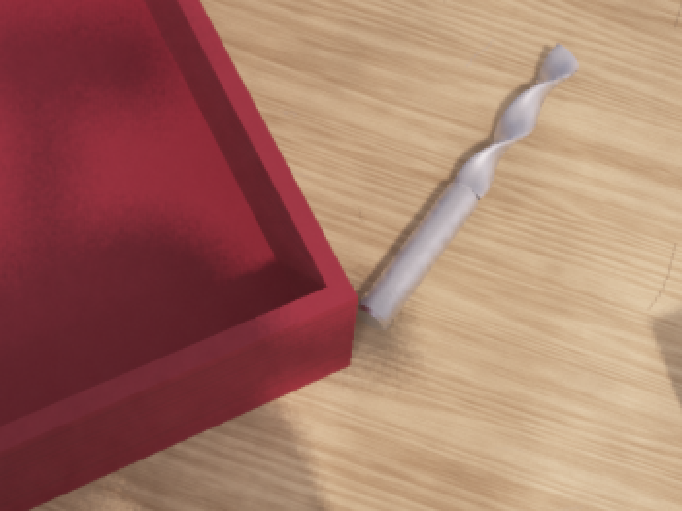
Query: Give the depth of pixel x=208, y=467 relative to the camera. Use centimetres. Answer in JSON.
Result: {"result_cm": 32}
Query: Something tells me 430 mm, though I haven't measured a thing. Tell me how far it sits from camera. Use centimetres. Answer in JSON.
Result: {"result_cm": 32}
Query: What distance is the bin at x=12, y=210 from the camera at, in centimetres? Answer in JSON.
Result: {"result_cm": 35.4}
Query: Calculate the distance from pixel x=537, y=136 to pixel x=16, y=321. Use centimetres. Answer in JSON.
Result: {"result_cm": 19.4}
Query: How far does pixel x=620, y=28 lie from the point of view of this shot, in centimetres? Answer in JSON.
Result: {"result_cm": 40.1}
